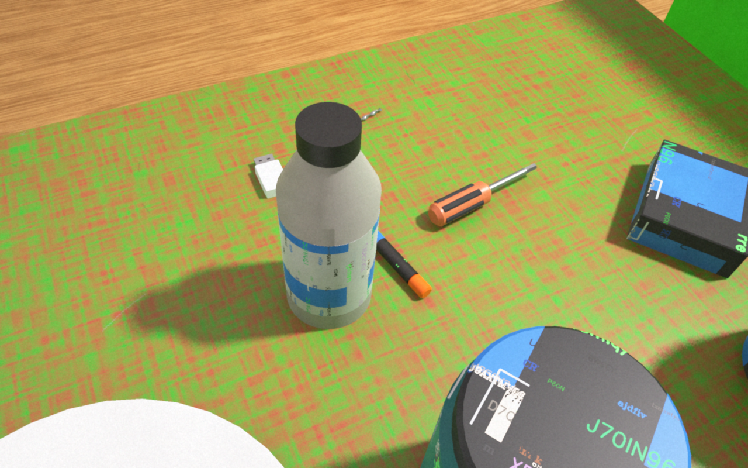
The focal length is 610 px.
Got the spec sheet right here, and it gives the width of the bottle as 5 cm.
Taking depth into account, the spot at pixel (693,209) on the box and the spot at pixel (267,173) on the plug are 29.1 cm apart.
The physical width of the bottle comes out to 5 cm.
